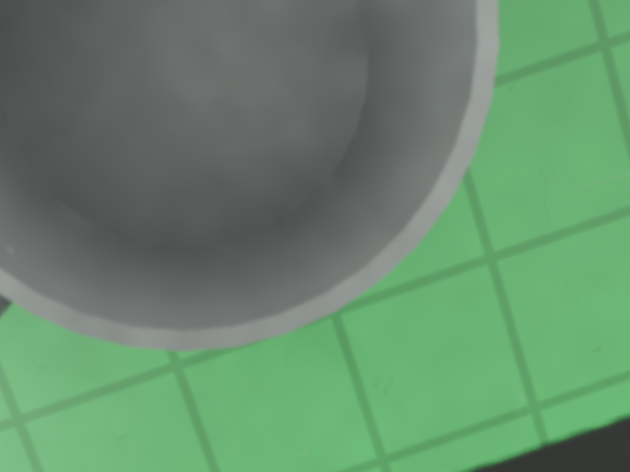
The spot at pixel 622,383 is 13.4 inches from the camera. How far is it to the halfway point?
6.7 inches
